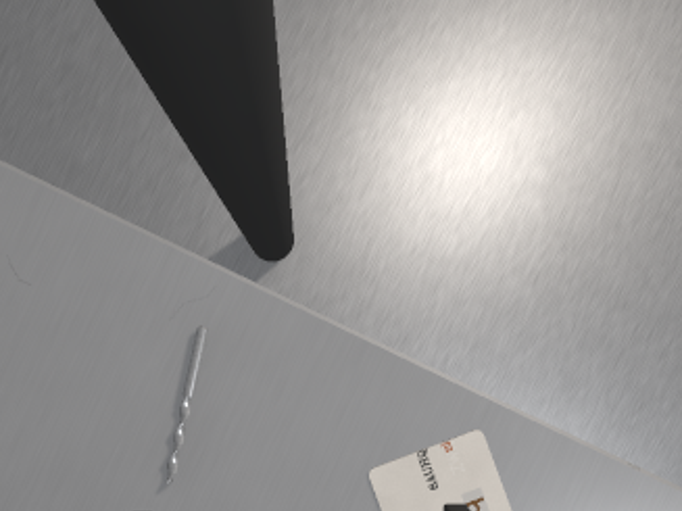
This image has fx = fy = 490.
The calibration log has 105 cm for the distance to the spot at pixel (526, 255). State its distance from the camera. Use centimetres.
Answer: It's 105 centimetres away.
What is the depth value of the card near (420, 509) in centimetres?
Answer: The camera is 20.3 centimetres from the card near (420, 509).
